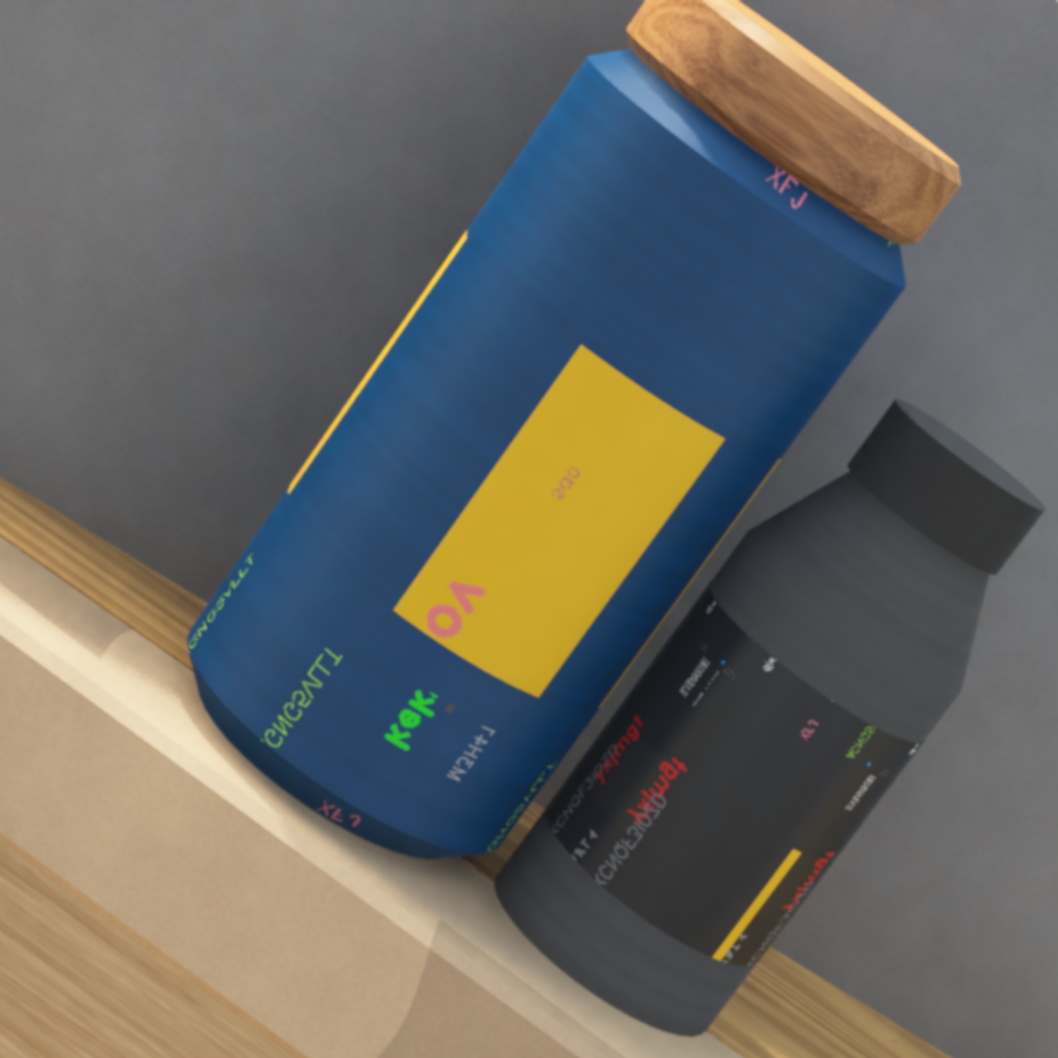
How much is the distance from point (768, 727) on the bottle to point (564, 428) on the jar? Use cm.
5.8 centimeters
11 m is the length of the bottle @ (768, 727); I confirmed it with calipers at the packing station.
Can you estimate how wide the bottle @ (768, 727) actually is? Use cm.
4.3 centimeters
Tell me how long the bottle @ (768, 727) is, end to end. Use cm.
It looks closer to 10.6 centimeters, so I'd double-check that 11 m.
